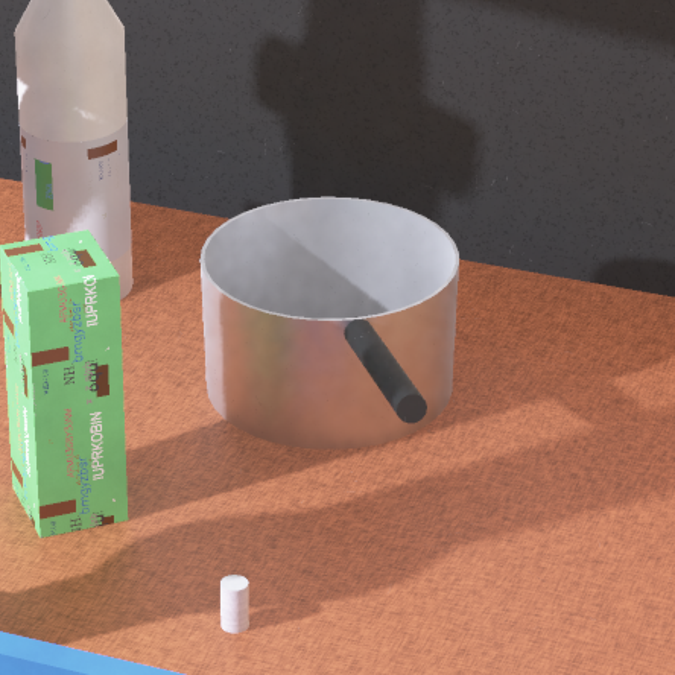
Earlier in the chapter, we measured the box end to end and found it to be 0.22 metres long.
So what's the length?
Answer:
0.22 metres
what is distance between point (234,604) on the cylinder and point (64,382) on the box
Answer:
0.21 metres
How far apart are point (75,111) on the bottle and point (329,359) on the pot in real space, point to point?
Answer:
0.32 metres
